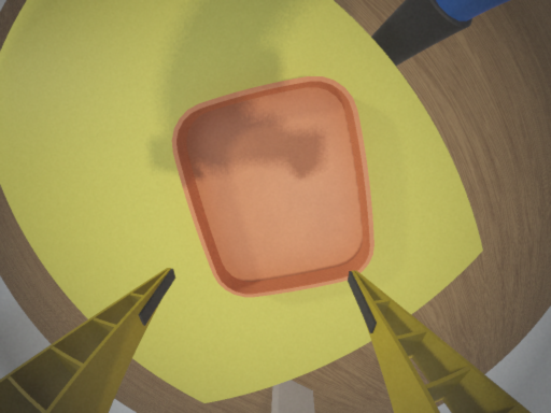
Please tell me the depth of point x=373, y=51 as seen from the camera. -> Approximately 197 mm
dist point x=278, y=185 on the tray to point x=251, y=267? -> Approximately 110 mm
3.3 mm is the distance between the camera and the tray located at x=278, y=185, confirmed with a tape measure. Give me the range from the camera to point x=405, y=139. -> Approximately 226 mm
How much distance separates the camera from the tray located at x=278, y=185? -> 3.3 mm can't be right. It looks like about 245 mm.
